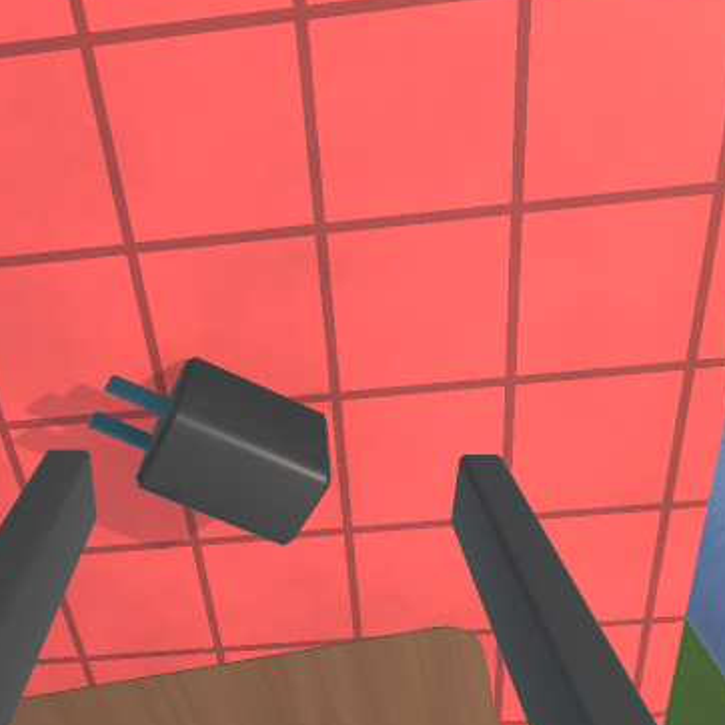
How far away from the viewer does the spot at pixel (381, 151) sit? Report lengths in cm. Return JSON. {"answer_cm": 17}
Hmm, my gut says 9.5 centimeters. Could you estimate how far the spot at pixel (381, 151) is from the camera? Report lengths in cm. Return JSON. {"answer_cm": 17}
